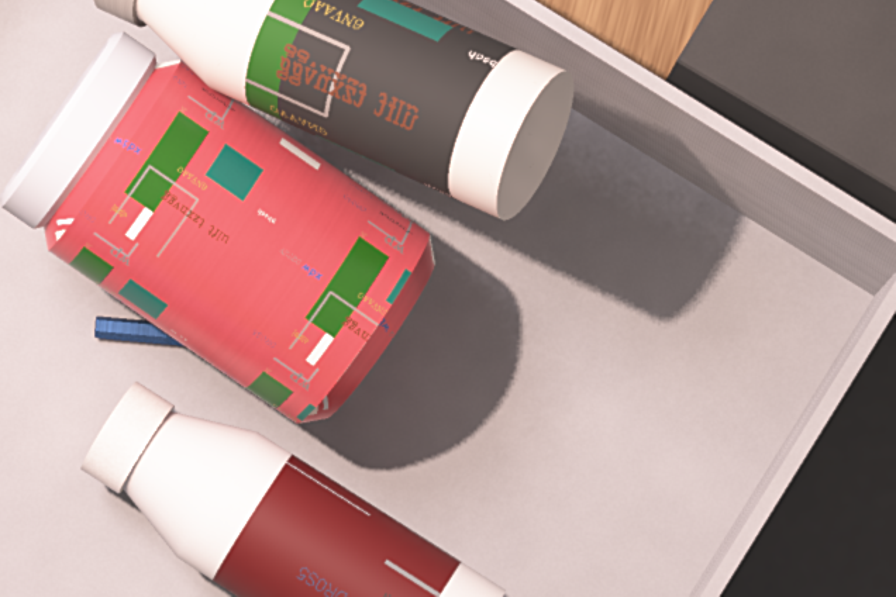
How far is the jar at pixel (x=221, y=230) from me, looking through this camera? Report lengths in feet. Around 5 ft
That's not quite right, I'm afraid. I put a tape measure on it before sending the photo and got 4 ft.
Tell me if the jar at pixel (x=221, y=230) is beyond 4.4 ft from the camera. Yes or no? No
